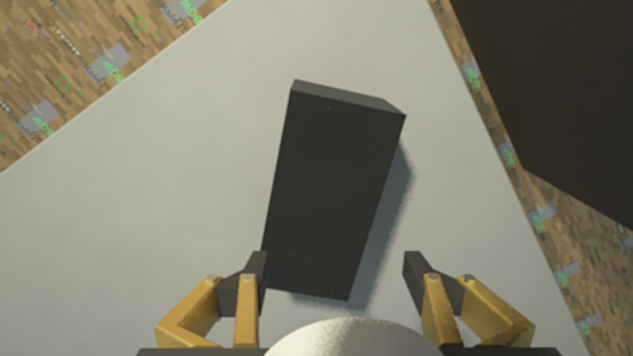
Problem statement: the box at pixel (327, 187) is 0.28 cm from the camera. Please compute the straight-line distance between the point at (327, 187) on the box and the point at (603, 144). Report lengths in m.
It's about 0.807 m.
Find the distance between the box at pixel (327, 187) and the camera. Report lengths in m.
It looks closer to 0.281 m, so I'd double-check that 0.28 cm.
